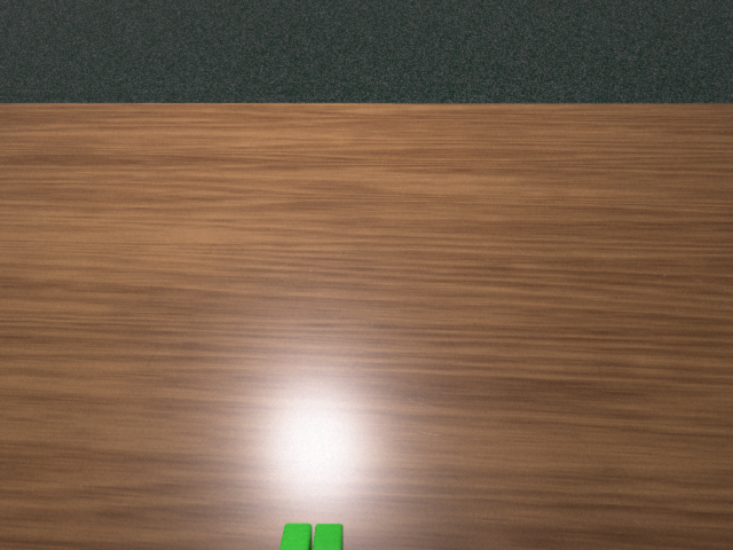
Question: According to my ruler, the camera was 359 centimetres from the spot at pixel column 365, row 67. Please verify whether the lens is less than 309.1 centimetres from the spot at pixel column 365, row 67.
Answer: No

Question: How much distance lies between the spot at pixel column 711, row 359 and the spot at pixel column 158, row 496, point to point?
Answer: About 30 centimetres

